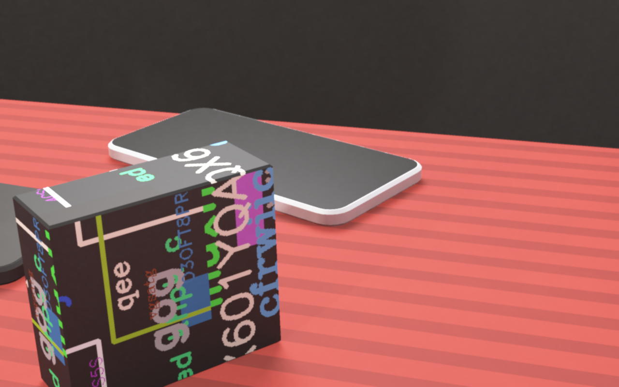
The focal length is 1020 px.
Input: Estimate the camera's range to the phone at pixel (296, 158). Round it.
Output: around 51 centimetres
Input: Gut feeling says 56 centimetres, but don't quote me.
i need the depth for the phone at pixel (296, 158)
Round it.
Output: around 51 centimetres
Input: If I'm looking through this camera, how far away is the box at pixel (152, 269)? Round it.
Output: around 32 centimetres
